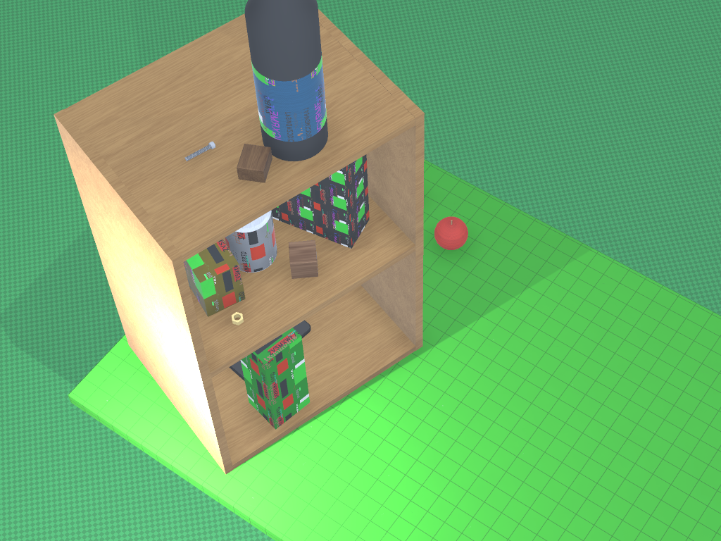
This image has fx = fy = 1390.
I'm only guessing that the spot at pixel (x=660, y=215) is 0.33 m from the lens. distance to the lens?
3.38 m.
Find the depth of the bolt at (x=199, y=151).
1.83 m.
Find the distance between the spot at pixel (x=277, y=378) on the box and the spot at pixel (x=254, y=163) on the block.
0.47 m.
